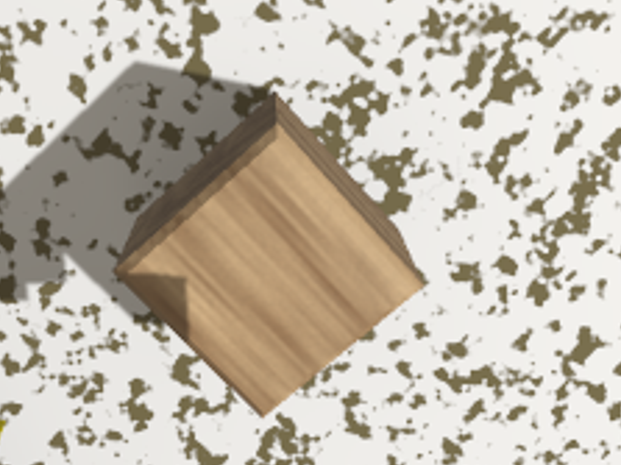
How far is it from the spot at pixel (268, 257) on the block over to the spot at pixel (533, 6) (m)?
0.053
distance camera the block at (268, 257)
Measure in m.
0.12
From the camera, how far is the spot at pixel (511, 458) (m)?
0.16
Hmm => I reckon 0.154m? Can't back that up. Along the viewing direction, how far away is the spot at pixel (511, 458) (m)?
0.16
